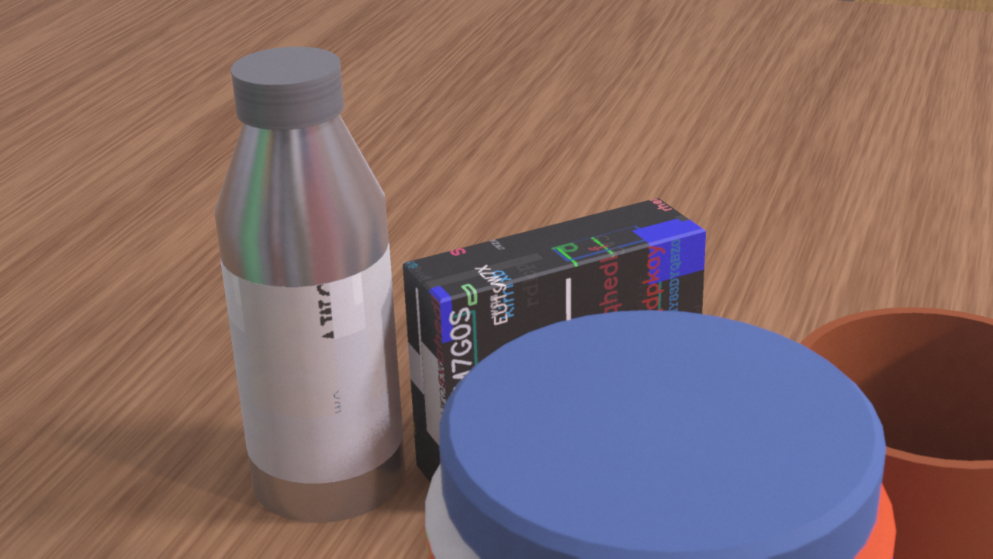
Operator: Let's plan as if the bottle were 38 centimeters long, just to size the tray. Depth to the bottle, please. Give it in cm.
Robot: 40 cm.
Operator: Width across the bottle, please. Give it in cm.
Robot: 4.8 cm.
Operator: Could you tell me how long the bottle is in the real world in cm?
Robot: 14.4 cm.
